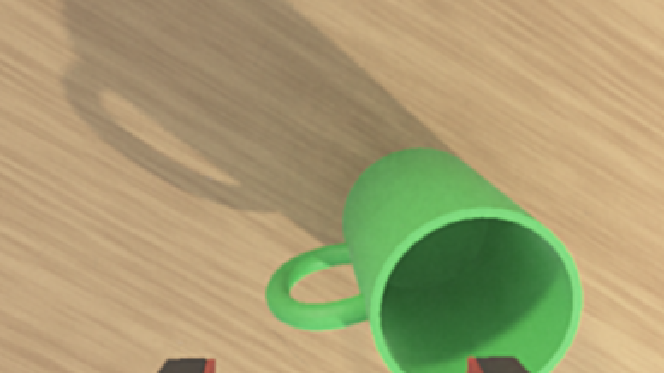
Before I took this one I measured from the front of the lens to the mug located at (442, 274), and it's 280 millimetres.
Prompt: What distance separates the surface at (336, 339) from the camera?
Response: Approx. 286 millimetres.

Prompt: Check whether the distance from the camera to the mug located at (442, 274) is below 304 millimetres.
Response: Yes.

